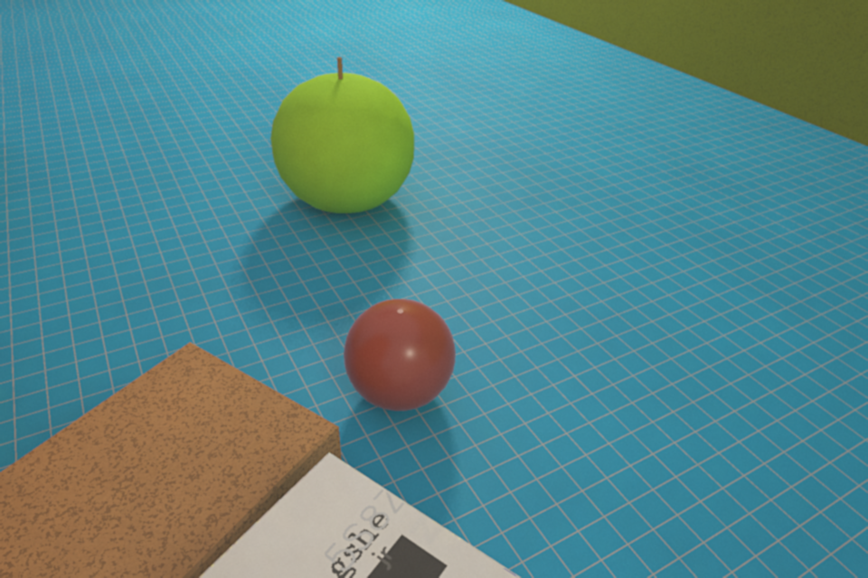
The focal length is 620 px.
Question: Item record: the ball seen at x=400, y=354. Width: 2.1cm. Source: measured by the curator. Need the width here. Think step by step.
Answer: True size = 2.1 cm, as given
There's nothing to calculate: the width is 2.1 cm.
